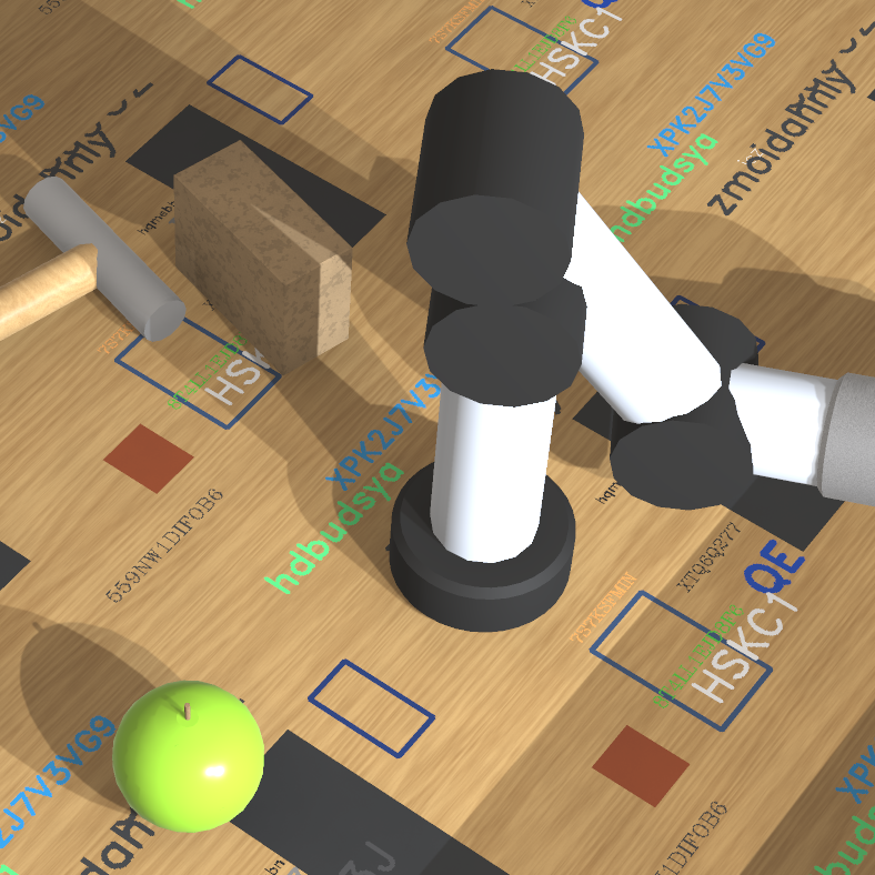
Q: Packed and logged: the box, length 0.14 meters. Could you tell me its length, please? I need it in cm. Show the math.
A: Actual size ≈ 14.0 cm (from the question)
No estimate is needed, so the answer is 14.0 cm.
